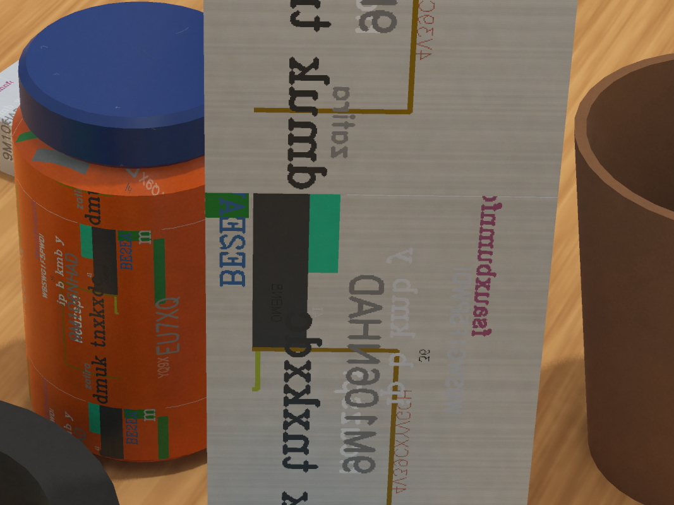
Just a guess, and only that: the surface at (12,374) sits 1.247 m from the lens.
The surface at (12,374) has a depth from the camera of 0.661 m.
